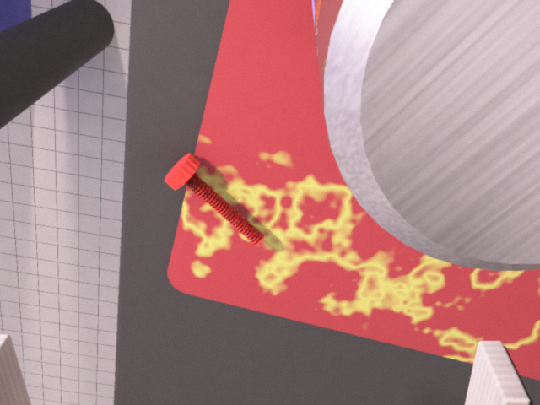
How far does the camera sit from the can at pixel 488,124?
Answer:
6.2 cm.
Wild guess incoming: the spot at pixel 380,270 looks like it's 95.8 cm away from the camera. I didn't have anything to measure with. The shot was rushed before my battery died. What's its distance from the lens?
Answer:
23.6 cm.
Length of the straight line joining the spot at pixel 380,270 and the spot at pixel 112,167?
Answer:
90 cm.
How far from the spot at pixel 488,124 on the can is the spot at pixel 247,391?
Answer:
24.1 cm.
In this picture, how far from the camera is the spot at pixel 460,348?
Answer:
25.5 cm.
